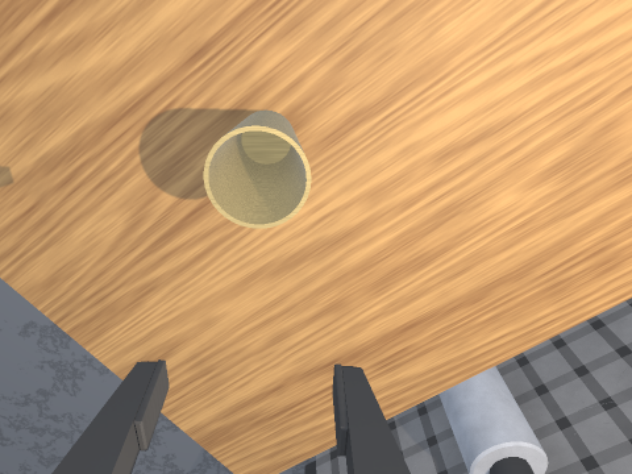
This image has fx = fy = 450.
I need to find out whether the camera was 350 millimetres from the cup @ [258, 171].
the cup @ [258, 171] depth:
368 millimetres
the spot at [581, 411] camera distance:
585 millimetres
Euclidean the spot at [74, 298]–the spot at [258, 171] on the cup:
236 millimetres
